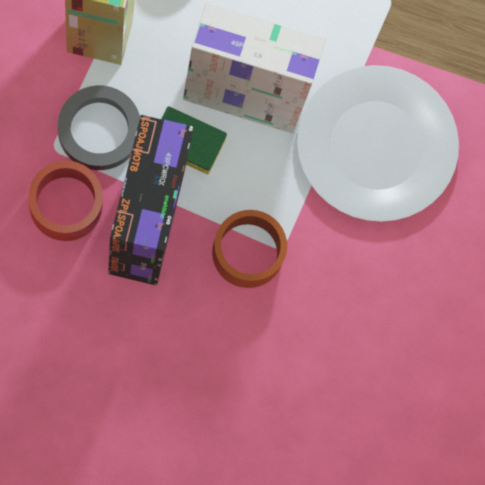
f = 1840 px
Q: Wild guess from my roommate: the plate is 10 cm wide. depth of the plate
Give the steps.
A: Real size: about 21.0 cm
Opposite edges: (321, 86), (434, 199)
Size in pixels = sqrt((434 - 321)^2 + (199 - 86)^2) = 160 px
Distance from the camera = focal length * real size / size in pixels = 1840 * 21.0 / 160 = 241.5 cm
